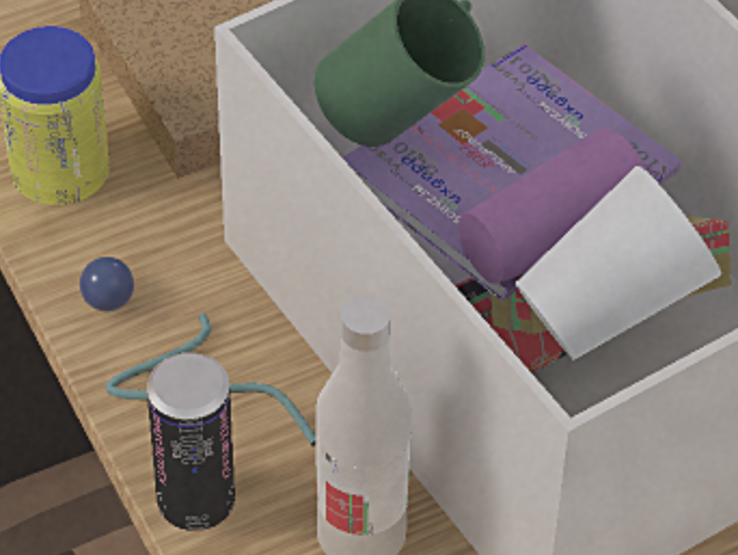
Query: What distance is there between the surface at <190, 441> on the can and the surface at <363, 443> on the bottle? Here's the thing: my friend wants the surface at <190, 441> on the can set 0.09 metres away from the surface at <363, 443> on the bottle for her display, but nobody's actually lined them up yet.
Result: 0.12 metres
